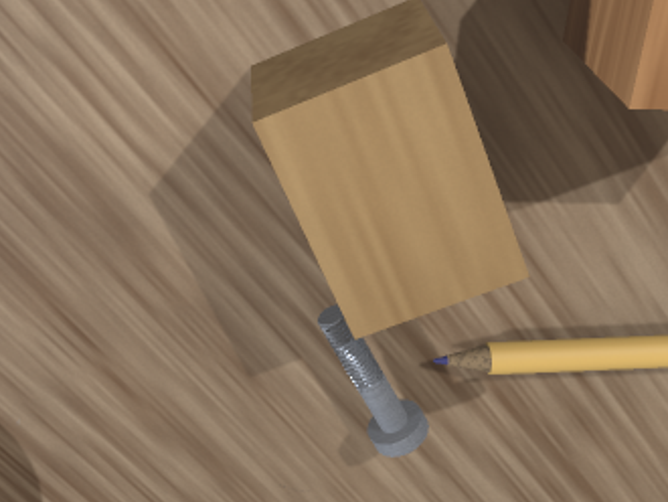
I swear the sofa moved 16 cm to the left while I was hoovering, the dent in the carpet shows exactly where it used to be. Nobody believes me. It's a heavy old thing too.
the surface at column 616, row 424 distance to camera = 26.4 cm.
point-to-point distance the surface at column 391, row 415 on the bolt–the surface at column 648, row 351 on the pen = 6.6 cm.
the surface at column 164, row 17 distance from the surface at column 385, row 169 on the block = 5.9 cm.
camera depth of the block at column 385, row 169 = 18.3 cm.
